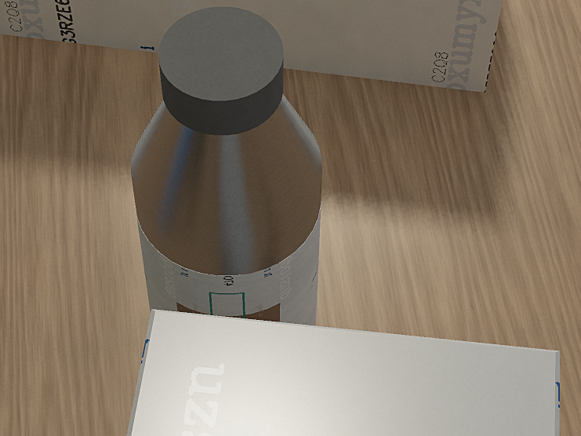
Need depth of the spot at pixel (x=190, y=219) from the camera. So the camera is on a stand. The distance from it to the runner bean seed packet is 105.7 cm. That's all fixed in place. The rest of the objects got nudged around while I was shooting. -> Roughly 36 cm.
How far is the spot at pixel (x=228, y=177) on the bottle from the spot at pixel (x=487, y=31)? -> Roughly 17.7 cm.
